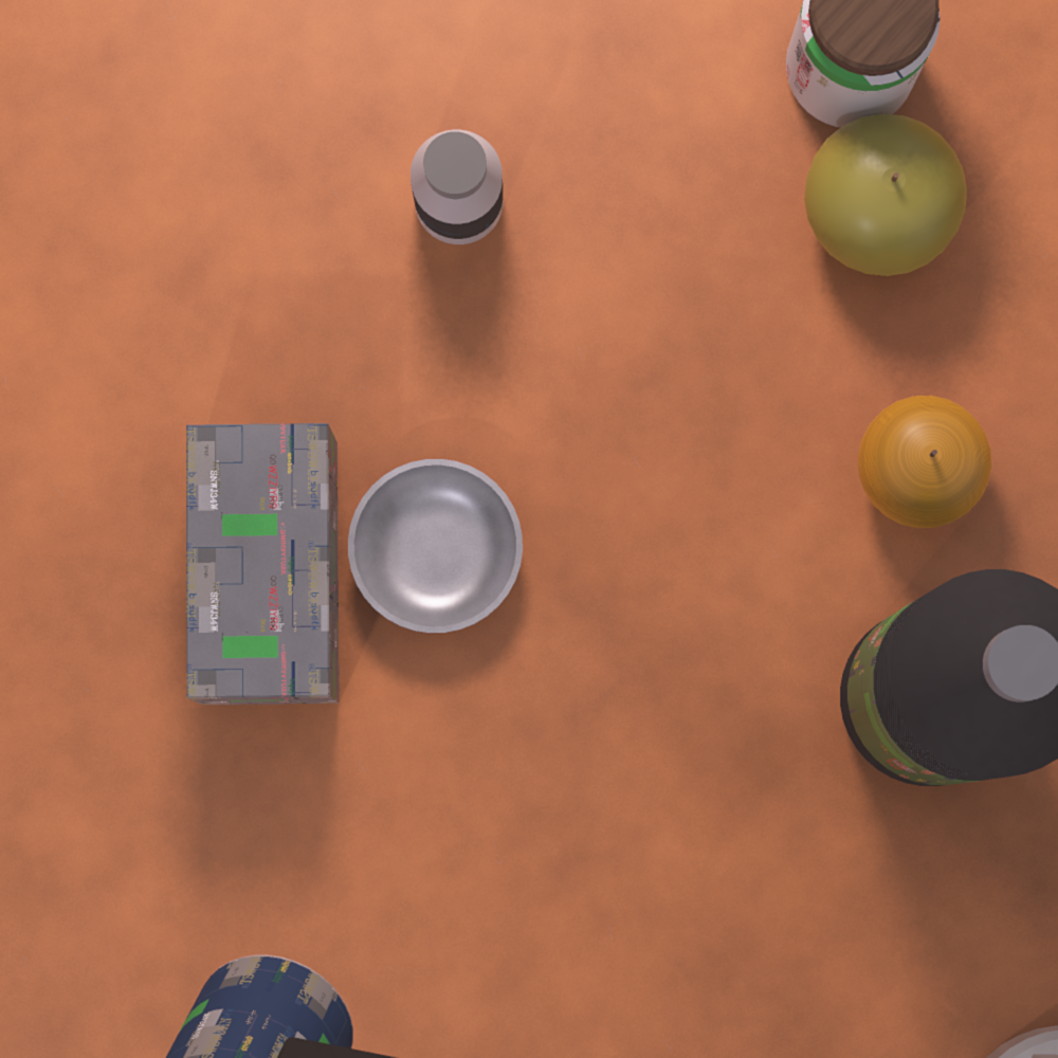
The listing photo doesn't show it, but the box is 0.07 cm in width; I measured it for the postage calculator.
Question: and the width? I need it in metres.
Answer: It looks closer to 0.07 metres, so I'd double-check that 0.07 cm.

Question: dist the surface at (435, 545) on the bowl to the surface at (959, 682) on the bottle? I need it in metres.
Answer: Roughly 0.36 metres.

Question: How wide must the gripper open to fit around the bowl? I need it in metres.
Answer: Roughly 0.08 metres.

